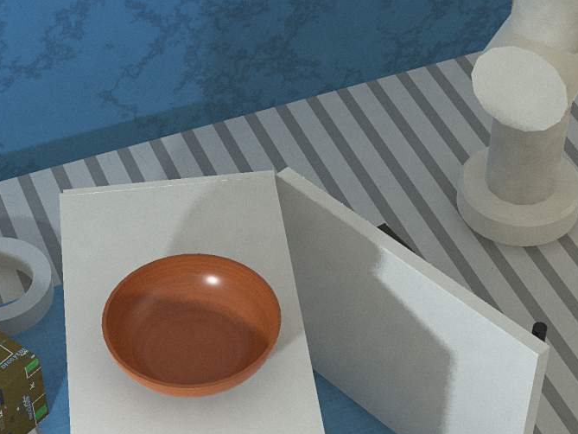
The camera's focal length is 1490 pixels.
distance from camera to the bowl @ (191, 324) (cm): 110
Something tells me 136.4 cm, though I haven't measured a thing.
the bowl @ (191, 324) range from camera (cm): 110
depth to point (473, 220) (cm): 146.7
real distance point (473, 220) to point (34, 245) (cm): 43.1
